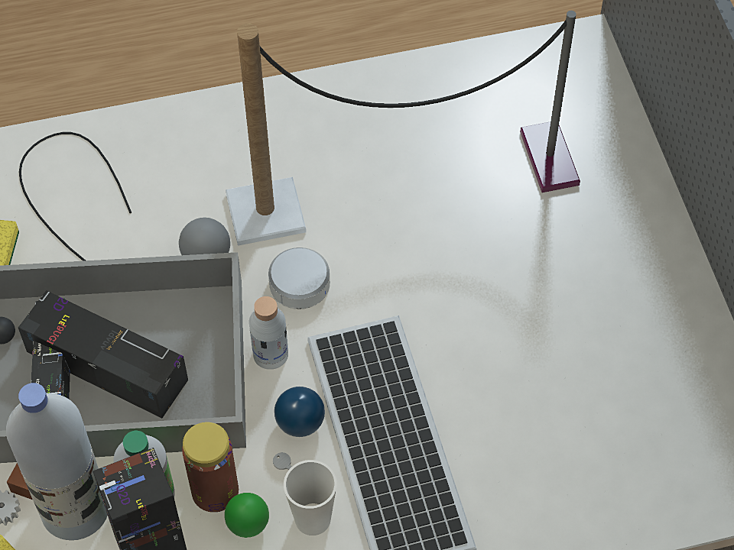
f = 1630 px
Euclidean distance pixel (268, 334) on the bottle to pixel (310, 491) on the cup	0.22 m
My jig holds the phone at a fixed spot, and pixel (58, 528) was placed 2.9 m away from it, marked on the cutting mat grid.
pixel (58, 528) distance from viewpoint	2.9 m
